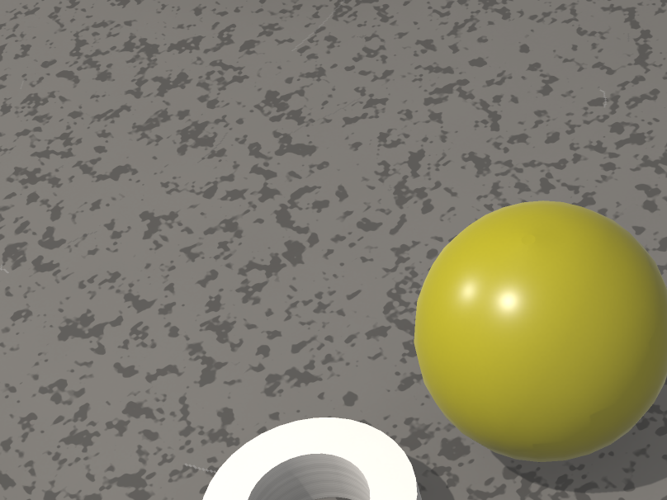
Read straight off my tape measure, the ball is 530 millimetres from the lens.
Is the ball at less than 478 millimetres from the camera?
no
